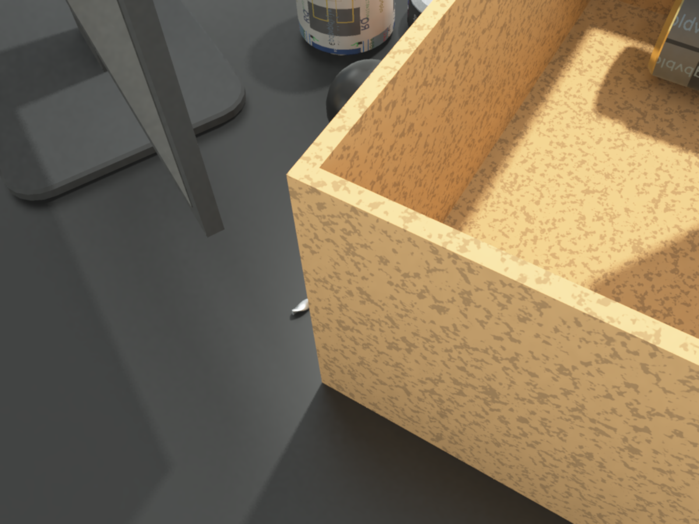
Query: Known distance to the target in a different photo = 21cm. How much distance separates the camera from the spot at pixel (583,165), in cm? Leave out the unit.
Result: 45
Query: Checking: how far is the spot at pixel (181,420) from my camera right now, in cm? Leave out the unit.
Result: 37
